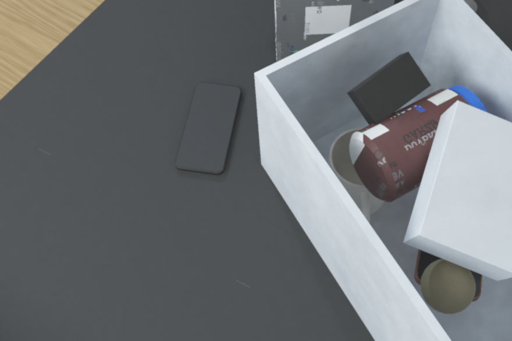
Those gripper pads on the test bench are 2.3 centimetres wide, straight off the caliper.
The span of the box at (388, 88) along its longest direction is 8.2 centimetres.
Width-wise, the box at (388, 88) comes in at 4.9 centimetres.
